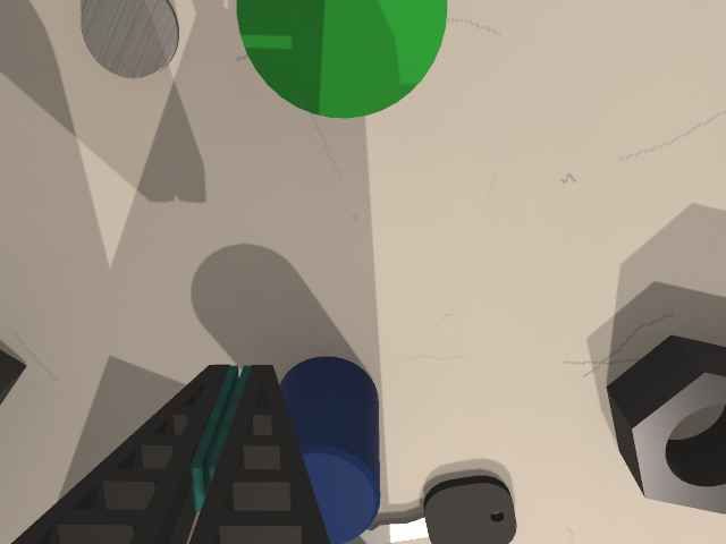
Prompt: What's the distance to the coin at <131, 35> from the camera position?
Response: Measured from the camera, the coin at <131, 35> is 155 millimetres away.

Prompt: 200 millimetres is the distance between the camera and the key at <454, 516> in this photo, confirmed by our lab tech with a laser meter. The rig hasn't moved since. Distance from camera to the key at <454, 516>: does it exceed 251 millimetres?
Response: nope

